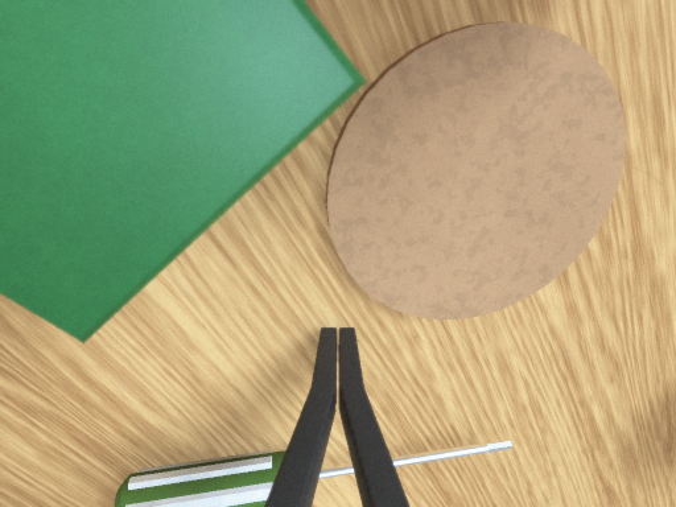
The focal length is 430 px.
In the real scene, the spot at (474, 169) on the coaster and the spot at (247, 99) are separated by 3.2 inches, point to point.
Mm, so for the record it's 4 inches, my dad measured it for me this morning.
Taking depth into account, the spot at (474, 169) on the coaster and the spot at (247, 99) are 4 inches apart.
